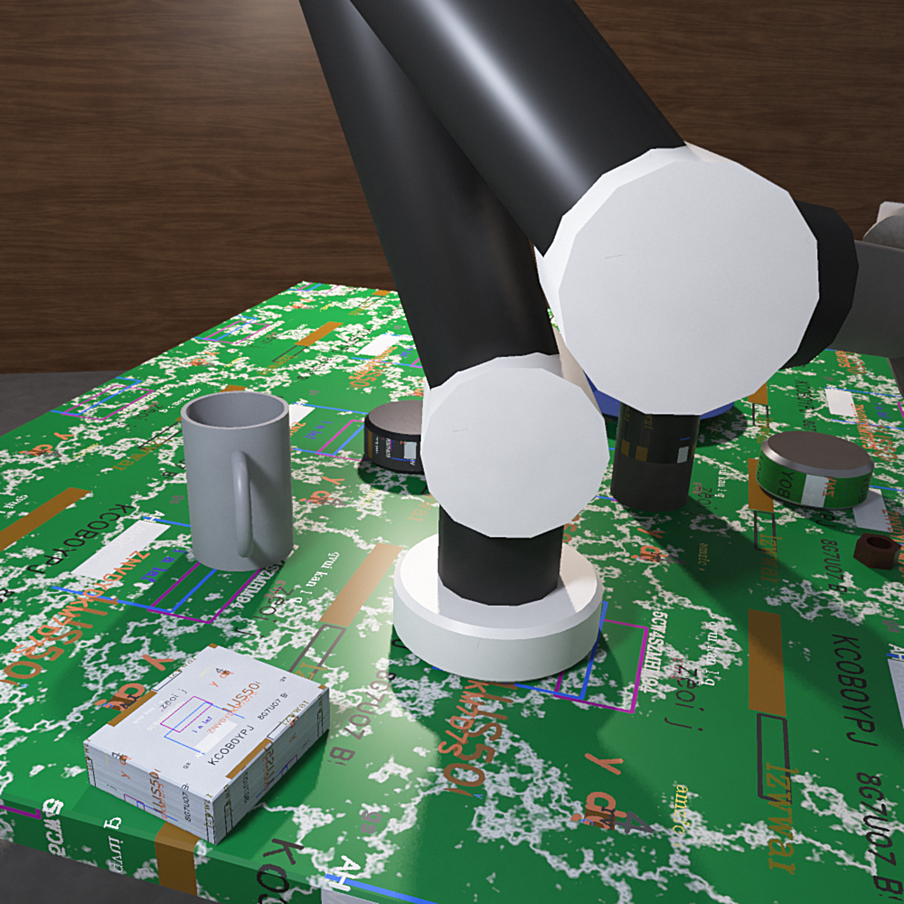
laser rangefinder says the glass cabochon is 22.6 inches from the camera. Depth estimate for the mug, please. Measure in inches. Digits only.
21.8
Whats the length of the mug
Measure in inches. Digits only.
4.7
